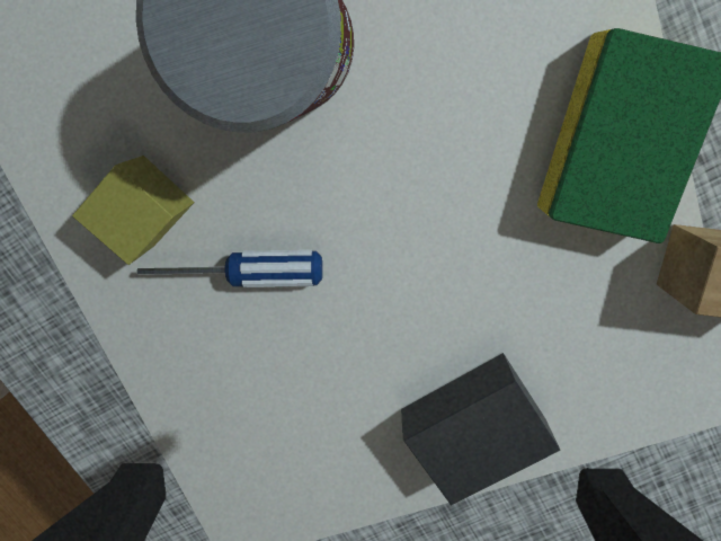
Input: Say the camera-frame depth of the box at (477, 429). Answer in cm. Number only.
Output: 34
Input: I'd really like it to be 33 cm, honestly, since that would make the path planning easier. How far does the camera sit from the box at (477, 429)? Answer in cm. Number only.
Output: 34
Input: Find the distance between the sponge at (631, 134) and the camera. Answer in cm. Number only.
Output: 29
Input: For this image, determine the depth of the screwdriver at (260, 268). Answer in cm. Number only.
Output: 32.9
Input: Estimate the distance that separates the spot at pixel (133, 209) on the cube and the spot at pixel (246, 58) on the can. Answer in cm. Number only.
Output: 12.8
